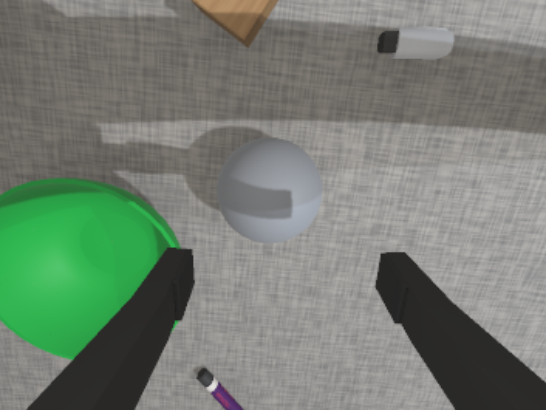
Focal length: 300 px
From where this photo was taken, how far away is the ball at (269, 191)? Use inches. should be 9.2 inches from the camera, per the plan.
Maybe 6.6 inches.
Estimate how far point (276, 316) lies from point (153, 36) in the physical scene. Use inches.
Estimated: 9.9 inches.
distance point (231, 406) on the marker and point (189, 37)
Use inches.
~13.3 inches
